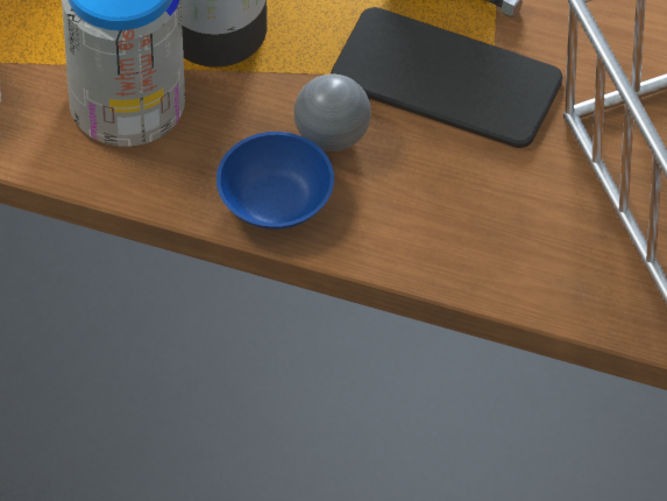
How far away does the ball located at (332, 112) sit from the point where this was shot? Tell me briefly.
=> Roughly 4.2 m from the viewpoint.
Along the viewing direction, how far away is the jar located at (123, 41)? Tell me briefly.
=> 4.14 m, roughly.
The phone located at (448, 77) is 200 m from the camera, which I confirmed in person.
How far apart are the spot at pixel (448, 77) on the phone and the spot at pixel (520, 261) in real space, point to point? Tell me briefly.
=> Estimated: 0.17 m.
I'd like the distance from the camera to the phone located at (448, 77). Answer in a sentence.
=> It looks closer to 4.28 m, so I'd double-check that 200 m.
